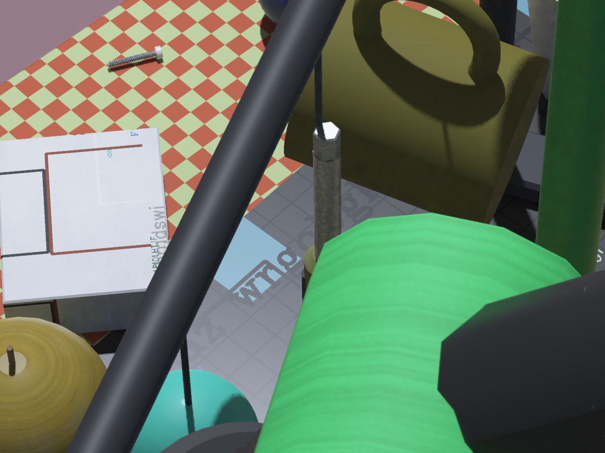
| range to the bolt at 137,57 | 1200 mm |
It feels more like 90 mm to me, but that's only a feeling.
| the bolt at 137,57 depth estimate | 1200 mm |
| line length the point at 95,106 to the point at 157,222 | 95 mm |
